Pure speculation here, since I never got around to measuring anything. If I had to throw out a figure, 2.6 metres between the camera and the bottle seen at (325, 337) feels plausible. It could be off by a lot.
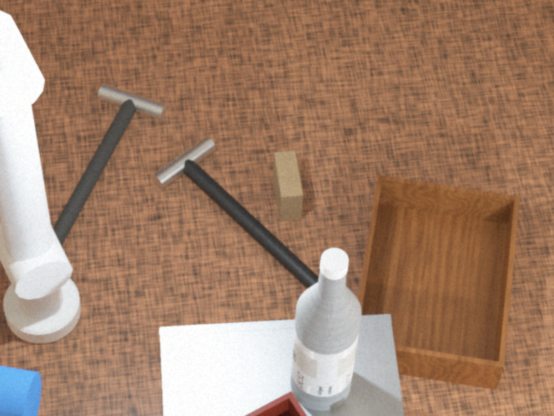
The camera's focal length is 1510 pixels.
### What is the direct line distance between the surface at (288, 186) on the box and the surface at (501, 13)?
The distance is about 0.55 metres.

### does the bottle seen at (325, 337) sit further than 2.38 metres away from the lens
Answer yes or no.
No

